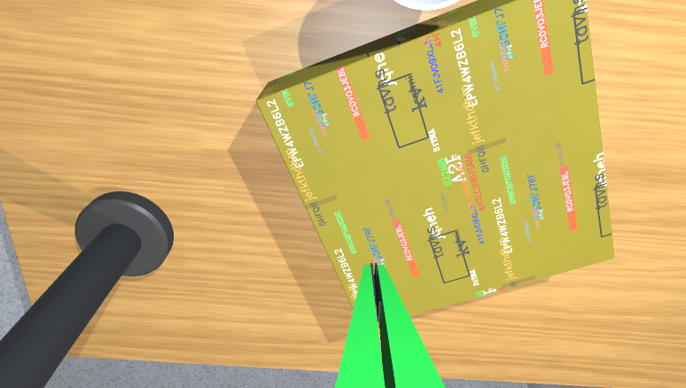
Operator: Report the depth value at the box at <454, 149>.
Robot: 34.3 centimetres
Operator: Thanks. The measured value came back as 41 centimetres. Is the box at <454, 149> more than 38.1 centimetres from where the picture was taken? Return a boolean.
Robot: True
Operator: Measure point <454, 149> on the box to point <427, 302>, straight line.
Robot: 18.2 centimetres
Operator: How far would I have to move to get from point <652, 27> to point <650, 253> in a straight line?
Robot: 28.2 centimetres
